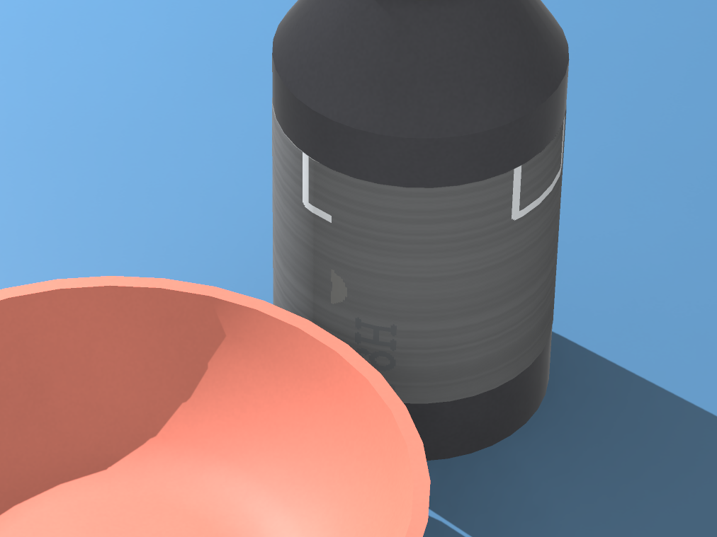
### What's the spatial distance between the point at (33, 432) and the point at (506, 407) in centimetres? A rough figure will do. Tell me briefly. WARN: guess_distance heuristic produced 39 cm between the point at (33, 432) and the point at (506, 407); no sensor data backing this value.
About 9 cm, straight-line.

